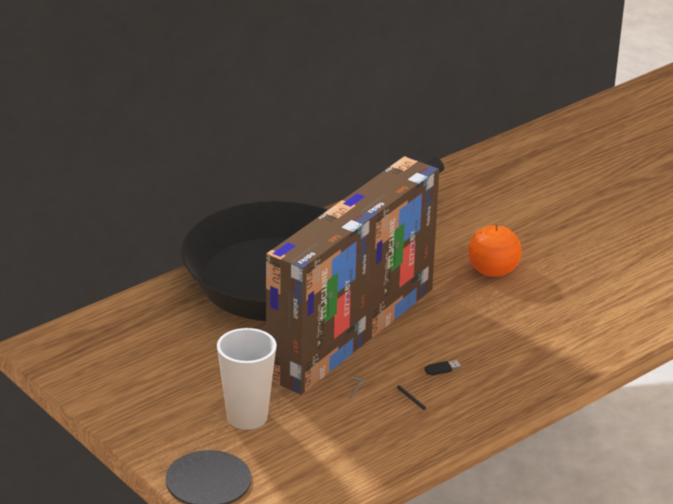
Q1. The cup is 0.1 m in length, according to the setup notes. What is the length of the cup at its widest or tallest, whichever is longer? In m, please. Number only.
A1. 0.1

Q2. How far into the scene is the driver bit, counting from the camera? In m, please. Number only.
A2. 1.9

